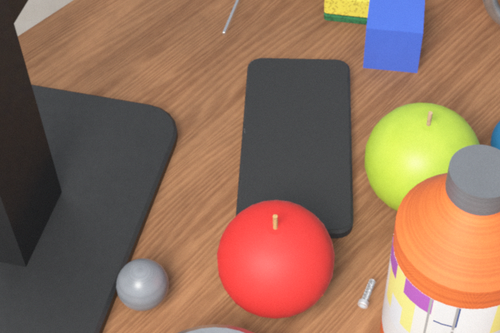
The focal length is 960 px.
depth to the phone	61.3 cm
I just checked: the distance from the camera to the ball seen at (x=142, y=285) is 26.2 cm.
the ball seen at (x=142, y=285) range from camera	26.2 cm
